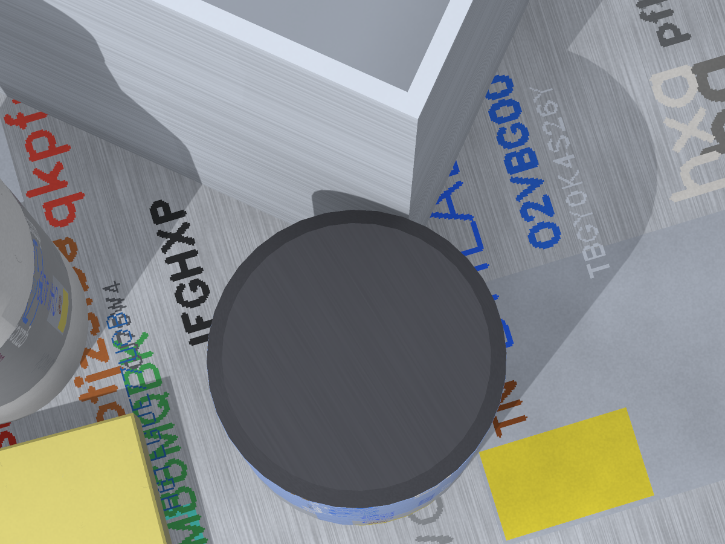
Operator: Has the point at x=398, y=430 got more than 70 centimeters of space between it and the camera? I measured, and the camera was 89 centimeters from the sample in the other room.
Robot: no
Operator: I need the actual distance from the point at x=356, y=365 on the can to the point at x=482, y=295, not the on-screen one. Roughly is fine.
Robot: 4 centimeters
